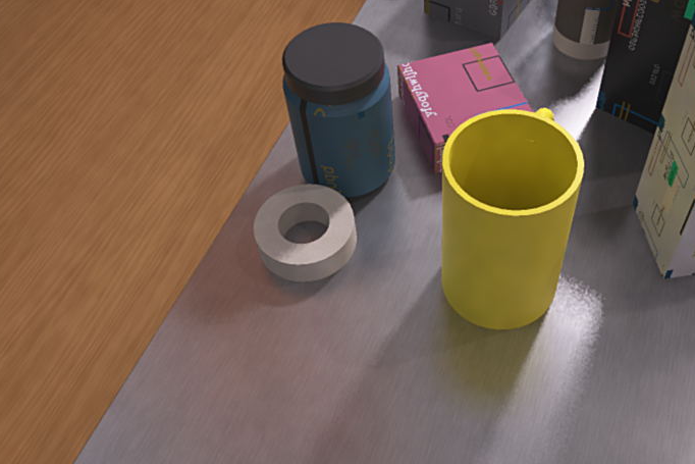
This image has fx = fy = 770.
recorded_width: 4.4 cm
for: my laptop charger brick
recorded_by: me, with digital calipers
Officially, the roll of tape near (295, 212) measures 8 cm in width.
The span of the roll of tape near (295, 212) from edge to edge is 8 cm.
